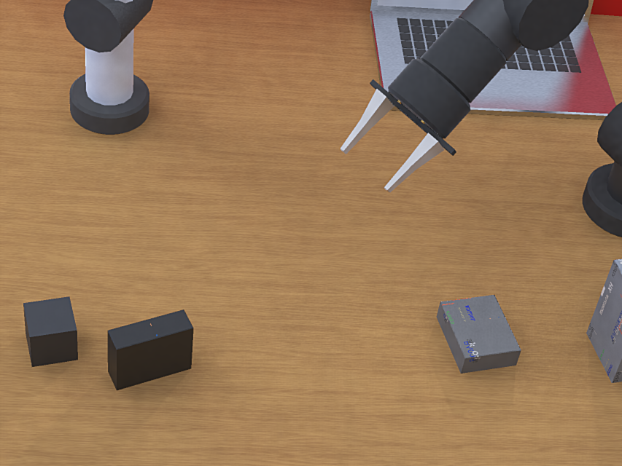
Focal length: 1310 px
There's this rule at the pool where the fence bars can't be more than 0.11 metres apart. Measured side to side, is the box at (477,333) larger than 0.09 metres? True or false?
False
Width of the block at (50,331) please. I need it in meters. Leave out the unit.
0.05
